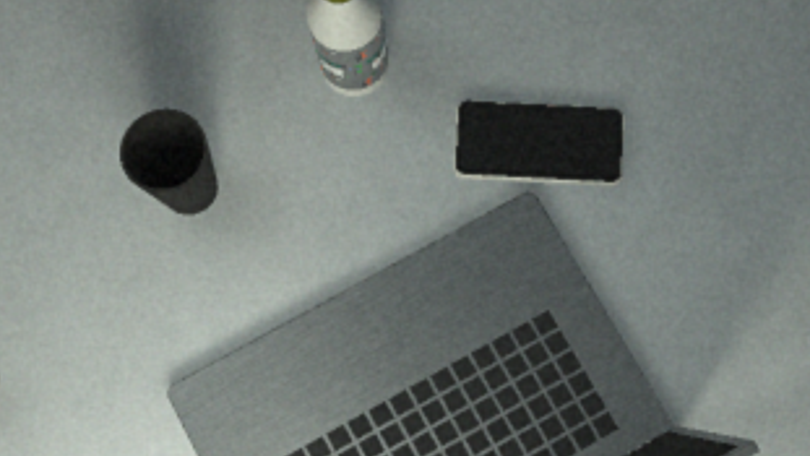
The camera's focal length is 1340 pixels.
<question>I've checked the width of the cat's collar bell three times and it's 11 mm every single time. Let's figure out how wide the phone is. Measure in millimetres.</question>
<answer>66</answer>
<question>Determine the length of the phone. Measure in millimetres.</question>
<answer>141</answer>
